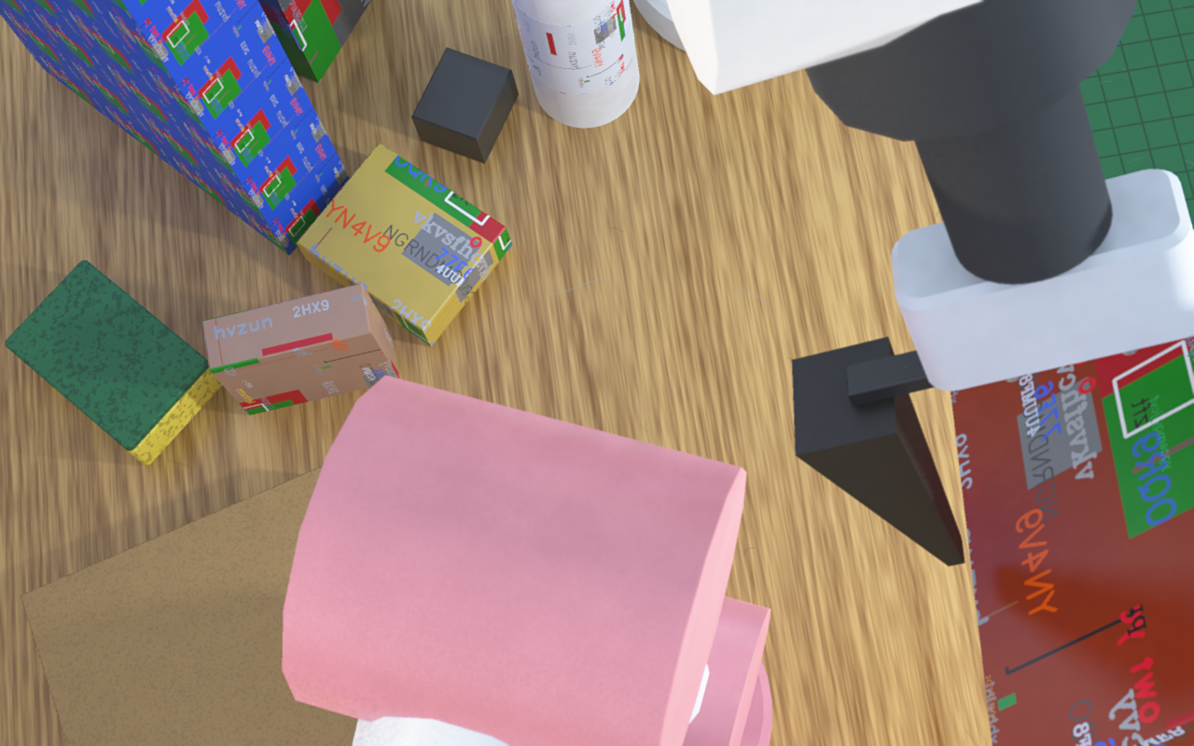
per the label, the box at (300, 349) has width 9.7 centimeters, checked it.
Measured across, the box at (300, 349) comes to 9.7 centimeters.
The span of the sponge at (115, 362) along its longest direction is 10.2 centimeters.
